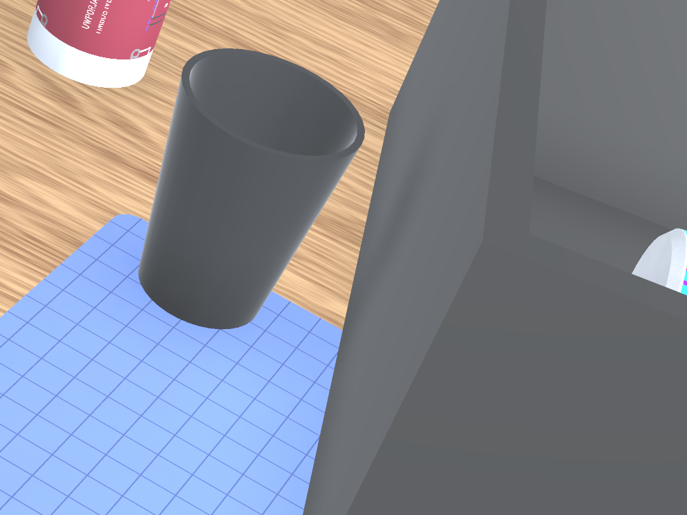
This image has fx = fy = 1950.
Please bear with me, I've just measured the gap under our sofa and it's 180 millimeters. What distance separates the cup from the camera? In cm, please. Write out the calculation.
Real size: about 10.4 cm
Endpoints: (223, 328), (283, 59)
Size in pixels = sqrt((283 - 223)^2 + (328 - 59)^2) = 276 px
Distance from the camera = focal length * real size / size in pixels = 1950 * 10.4 / 276 = 73.5 cm
